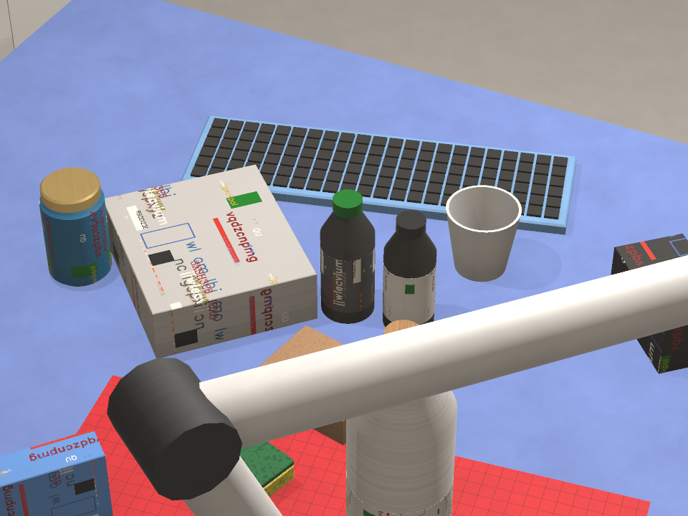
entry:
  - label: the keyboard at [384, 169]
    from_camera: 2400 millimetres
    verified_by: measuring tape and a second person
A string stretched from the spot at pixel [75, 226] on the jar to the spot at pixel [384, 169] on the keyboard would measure 459 millimetres.
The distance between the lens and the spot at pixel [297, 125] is 2485 millimetres.
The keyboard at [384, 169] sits 2400 millimetres from the camera.
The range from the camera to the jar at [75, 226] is 2173 millimetres.
